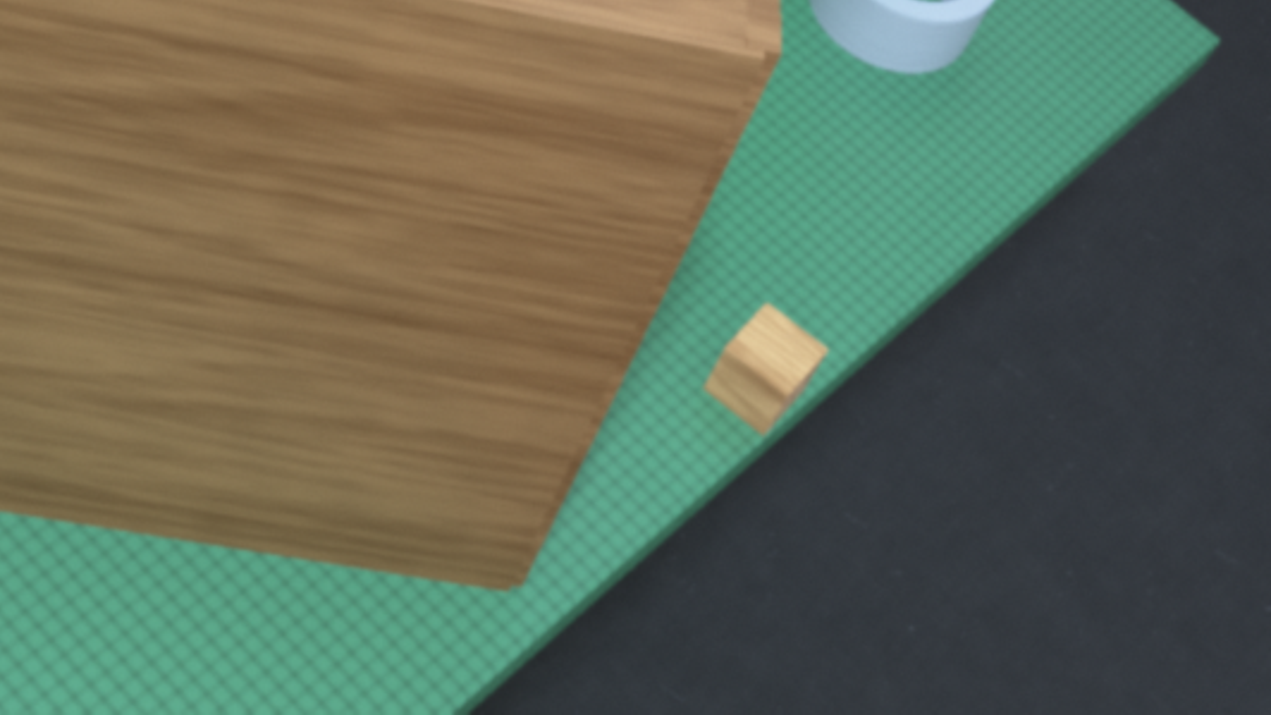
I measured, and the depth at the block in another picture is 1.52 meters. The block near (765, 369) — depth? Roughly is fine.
Maybe 1.16 meters.
